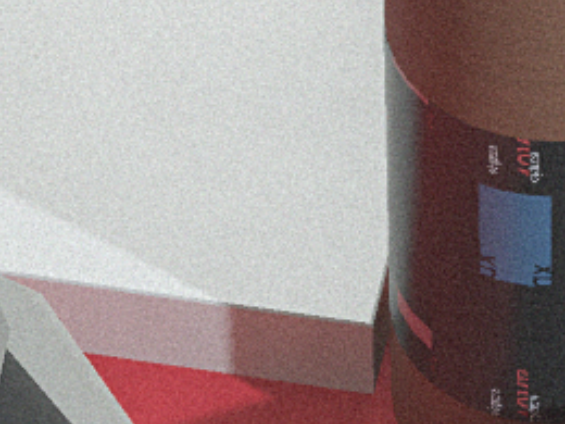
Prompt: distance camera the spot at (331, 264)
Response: 1.99 m

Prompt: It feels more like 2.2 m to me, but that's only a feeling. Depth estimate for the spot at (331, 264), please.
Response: 1.99 m

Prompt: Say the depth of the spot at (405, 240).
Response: 1.92 m

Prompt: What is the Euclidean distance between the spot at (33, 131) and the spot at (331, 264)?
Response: 0.1 m

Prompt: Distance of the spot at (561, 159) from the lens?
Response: 1.86 m

